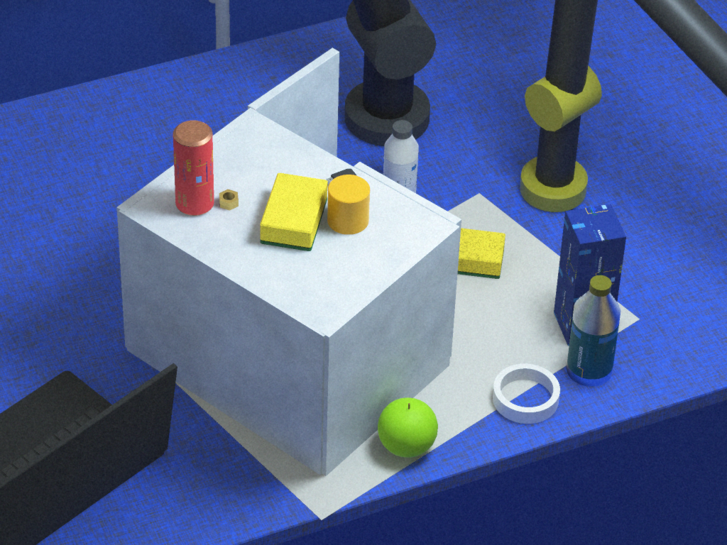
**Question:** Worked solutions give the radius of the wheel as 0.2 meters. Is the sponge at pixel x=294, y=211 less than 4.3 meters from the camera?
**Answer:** Yes

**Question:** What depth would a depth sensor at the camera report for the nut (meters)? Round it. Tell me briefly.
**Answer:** Looks like 3.4 meters.

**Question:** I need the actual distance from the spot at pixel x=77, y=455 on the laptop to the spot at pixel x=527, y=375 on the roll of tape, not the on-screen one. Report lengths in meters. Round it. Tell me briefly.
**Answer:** That's roughly 0.7 meters.

